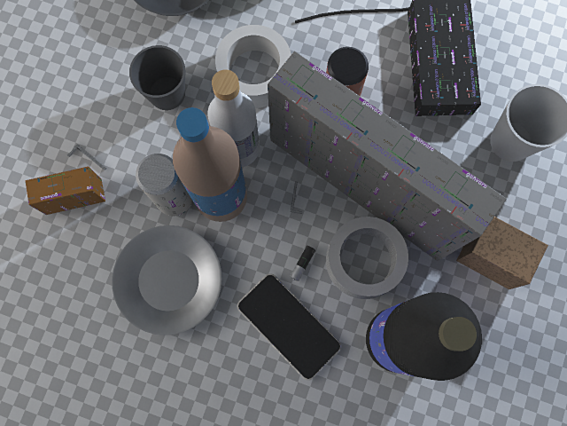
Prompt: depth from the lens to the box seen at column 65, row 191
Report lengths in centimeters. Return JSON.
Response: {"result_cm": 84.6}

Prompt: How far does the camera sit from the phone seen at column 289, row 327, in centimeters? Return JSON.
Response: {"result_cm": 86.5}

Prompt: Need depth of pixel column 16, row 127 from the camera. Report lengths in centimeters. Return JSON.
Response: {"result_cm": 93.4}

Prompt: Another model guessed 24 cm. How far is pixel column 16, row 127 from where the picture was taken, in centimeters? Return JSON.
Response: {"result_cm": 93.4}

